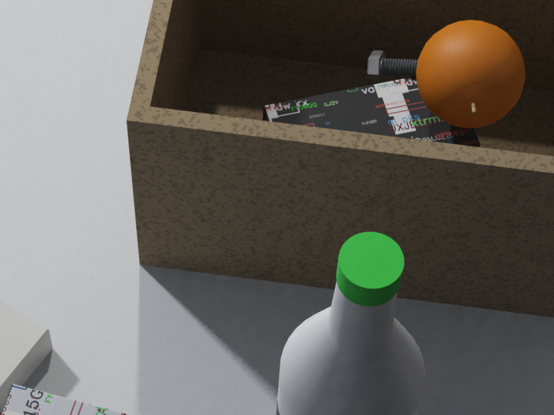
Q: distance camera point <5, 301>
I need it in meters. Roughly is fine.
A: 1.01
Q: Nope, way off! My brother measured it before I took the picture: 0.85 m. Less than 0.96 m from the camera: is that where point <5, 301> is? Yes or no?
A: yes
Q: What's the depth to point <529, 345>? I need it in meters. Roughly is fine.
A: 0.85
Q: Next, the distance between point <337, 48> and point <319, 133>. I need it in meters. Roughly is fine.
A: 0.2
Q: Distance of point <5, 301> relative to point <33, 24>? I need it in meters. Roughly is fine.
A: 0.2
